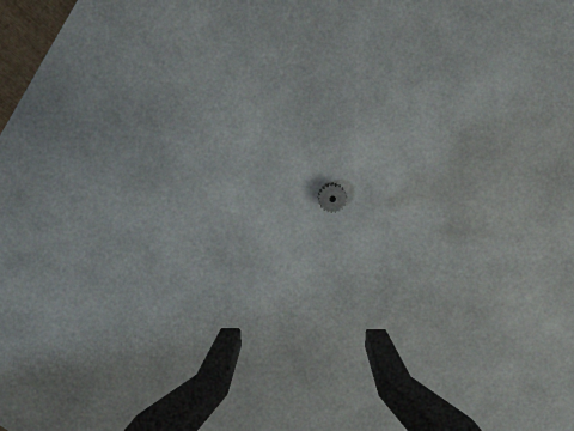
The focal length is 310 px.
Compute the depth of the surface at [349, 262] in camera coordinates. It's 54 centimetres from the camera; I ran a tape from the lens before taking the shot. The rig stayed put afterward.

54 centimetres

